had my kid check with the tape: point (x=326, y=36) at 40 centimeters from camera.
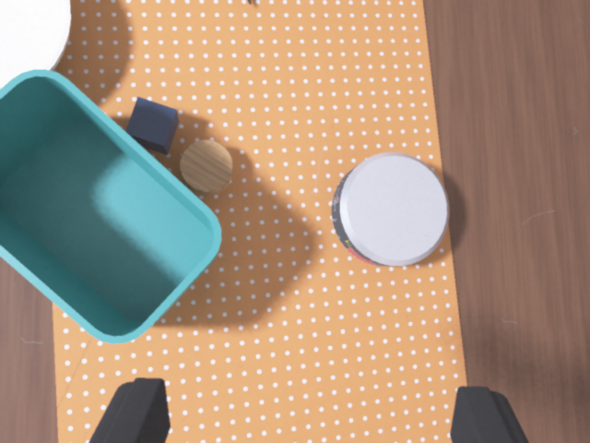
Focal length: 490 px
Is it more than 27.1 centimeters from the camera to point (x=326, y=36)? Yep.
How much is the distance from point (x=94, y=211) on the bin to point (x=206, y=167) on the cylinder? 8.7 centimeters.
